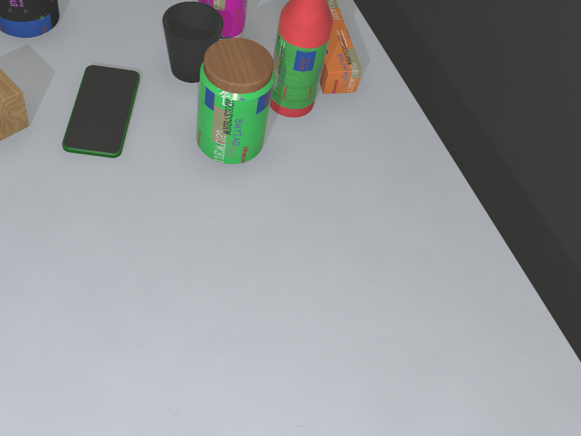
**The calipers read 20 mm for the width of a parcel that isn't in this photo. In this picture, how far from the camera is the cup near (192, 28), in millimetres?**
964

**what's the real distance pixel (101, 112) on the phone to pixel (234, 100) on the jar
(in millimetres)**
195

